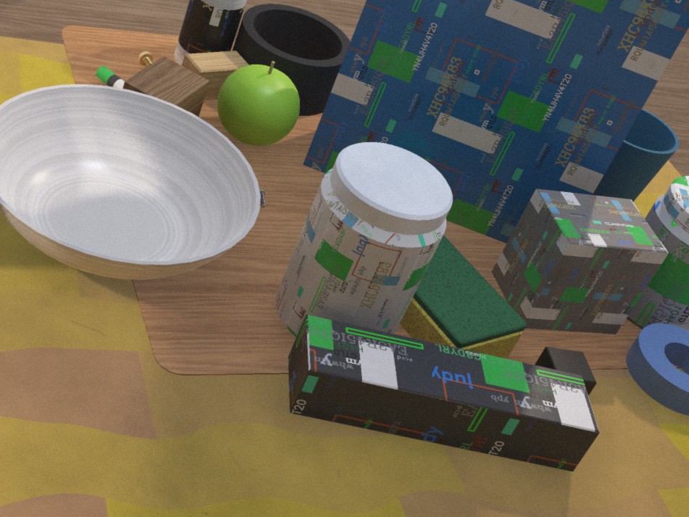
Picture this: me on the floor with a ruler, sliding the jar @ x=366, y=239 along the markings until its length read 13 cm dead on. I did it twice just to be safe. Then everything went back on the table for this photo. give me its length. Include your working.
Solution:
True span = 13.0 cm (as stated)
No estimate is needed, so the answer is 13.0 cm.
